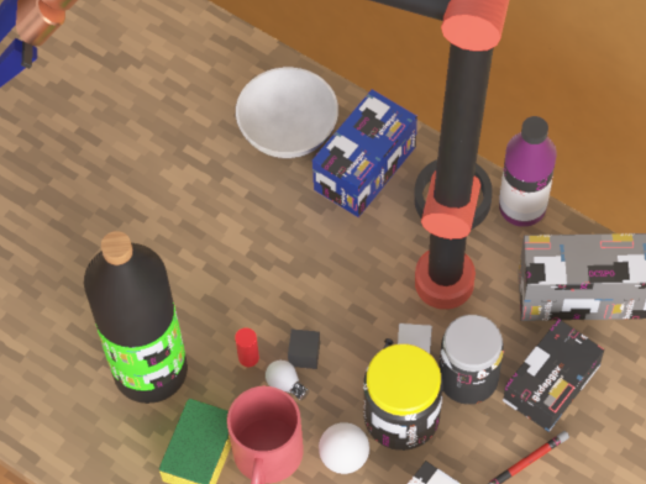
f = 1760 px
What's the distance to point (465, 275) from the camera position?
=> 2.07 m
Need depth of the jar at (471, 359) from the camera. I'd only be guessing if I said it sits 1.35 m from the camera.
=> 1.94 m
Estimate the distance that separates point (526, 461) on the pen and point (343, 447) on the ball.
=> 0.21 m
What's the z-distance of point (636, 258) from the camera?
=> 2.01 m
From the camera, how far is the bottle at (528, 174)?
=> 2.03 m
